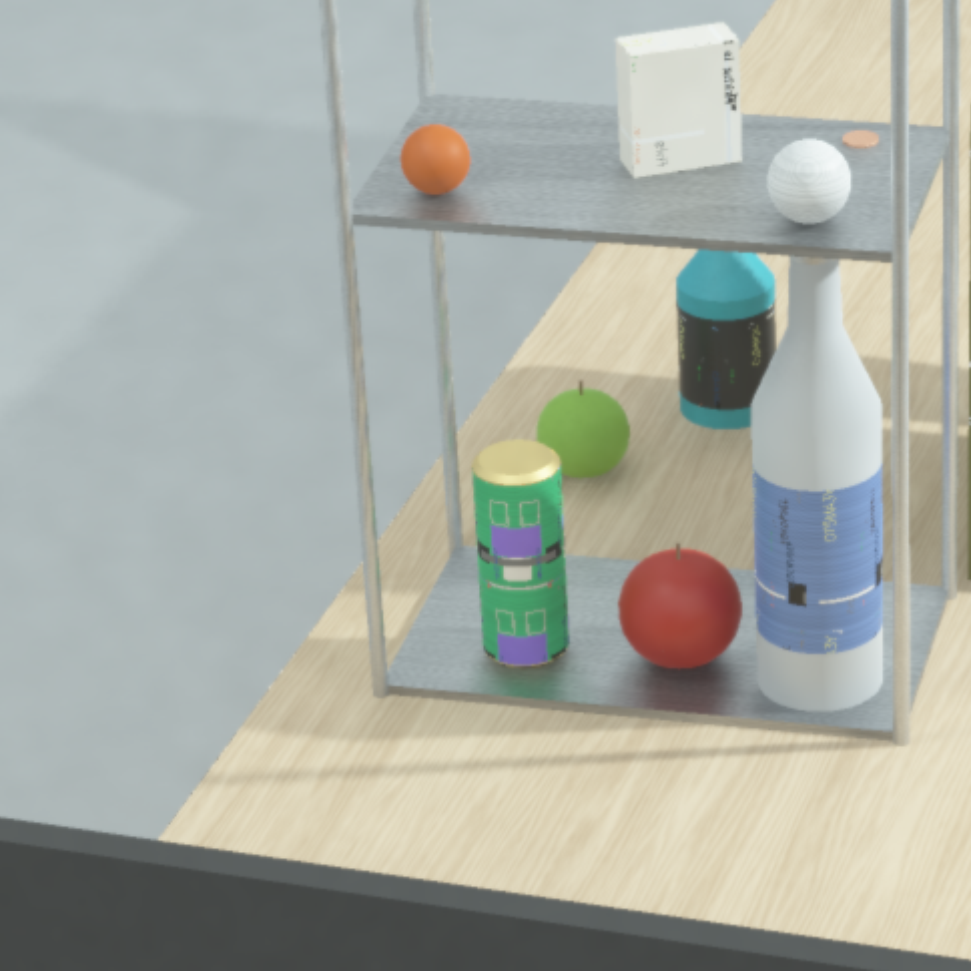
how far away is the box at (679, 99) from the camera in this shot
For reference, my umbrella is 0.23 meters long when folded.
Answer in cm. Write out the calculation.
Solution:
True size ≈ 7.1 cm
Edges: (619, 104), (739, 96)
Size in pixels = √((739 − 619)² + (104 − 96)²) = 120 px
Focal length ≈ 4110 px
Depth = focal length × true size / size in pixels = 4110 × 7.1 / 120 = 243.2 cm
